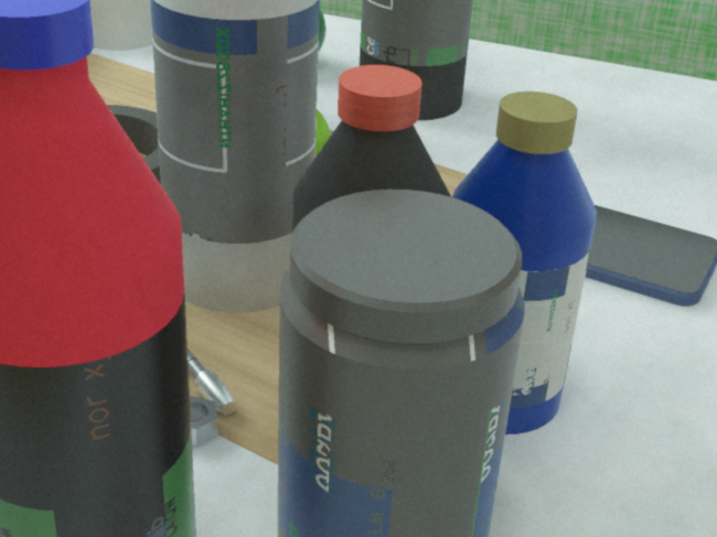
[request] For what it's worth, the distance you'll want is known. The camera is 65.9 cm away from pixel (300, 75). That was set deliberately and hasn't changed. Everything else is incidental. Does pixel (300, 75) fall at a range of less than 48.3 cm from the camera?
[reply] no
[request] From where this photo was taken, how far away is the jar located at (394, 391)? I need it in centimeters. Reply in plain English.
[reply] That's 43.6 cm.
